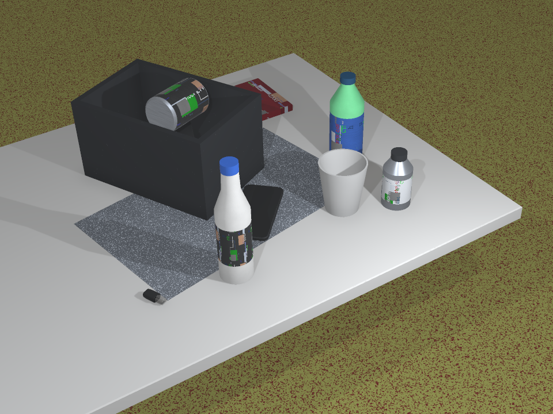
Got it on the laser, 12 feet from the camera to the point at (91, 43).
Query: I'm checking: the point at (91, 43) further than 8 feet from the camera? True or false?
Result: true
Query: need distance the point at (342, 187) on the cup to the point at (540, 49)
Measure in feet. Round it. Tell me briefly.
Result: It comes to 8 feet.
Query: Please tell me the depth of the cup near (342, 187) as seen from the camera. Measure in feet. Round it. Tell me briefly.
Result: It's 5 feet away.
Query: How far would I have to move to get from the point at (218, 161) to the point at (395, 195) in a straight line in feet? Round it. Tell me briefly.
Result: It comes to 1 foot.
